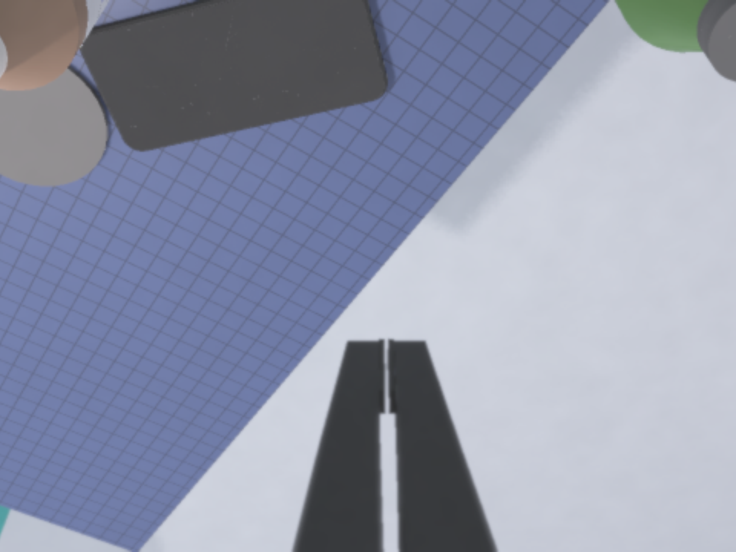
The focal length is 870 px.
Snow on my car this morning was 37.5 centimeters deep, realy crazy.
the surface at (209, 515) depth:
217.6 centimeters
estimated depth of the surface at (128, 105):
48.7 centimeters
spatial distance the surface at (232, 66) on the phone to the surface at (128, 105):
6.5 centimeters
